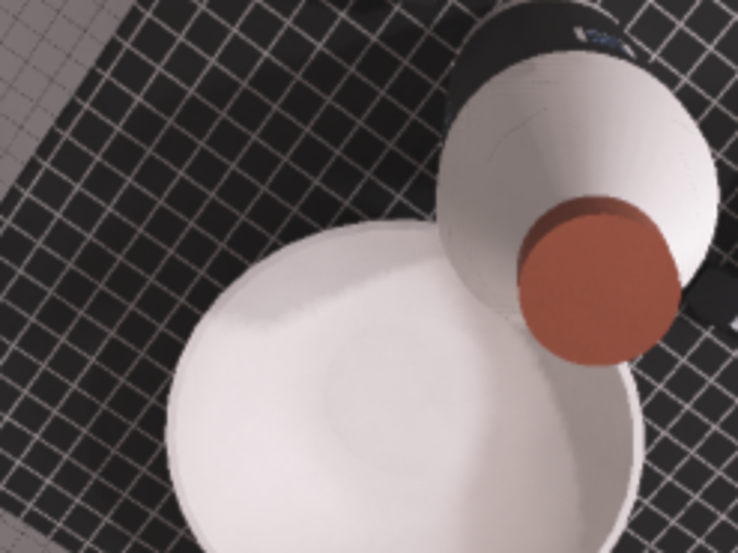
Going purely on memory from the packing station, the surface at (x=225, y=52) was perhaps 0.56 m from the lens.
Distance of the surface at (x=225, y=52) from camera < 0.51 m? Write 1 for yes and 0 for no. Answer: 1
